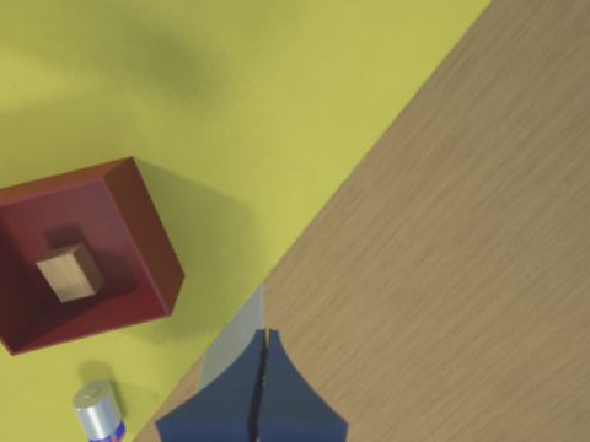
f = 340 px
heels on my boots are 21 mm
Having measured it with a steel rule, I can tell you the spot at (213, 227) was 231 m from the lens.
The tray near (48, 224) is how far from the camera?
That's 216 mm.
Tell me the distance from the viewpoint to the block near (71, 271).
Maybe 213 mm.
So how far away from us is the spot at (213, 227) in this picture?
231 m can't be right. It looks like about 231 mm.
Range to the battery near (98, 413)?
It's 256 mm away.
